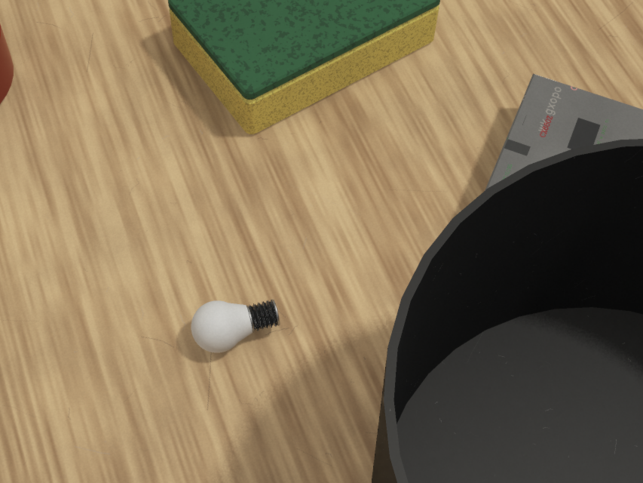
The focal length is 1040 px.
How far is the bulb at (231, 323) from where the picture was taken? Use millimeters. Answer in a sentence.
The bulb at (231, 323) has a depth from the camera of 423 mm.

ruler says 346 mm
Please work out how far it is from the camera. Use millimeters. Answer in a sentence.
The bulb at (231, 323) has a depth from the camera of 346 mm.

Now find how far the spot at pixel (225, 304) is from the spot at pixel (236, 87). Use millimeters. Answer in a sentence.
The 3D distance between the spot at pixel (236, 87) and the spot at pixel (225, 304) comes to 89 mm.

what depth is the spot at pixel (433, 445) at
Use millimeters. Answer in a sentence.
The camera is separated from the spot at pixel (433, 445) by 338 mm.

